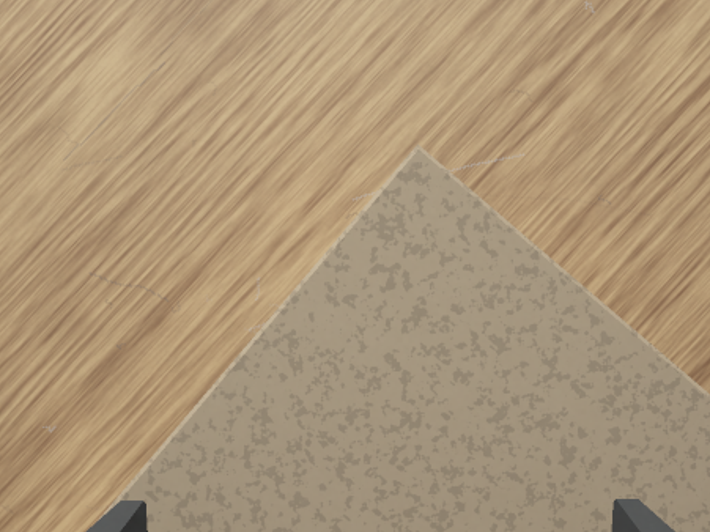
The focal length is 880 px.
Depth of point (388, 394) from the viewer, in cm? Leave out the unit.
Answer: 16.6
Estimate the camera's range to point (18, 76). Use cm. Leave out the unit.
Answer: 22
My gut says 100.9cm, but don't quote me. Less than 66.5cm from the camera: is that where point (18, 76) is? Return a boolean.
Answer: True
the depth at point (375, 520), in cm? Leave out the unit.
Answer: 16.5
